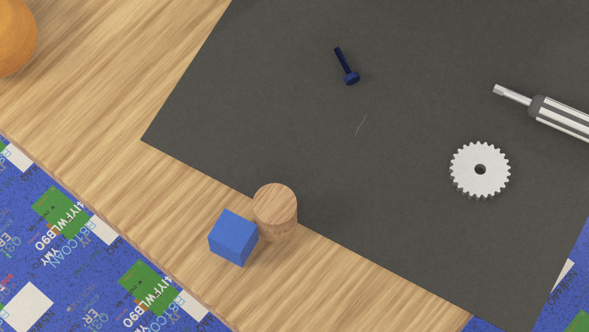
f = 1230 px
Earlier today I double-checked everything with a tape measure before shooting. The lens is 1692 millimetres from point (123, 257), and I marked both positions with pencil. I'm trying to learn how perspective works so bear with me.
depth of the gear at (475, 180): 1069 millimetres
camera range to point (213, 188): 1079 millimetres
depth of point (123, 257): 1692 millimetres
